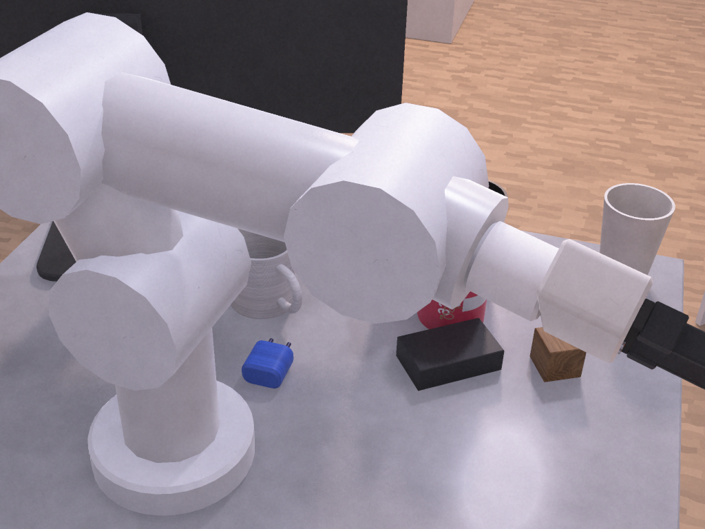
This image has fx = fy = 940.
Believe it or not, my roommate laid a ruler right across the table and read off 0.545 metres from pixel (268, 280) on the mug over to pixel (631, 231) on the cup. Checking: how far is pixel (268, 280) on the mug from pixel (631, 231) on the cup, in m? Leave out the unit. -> 0.545
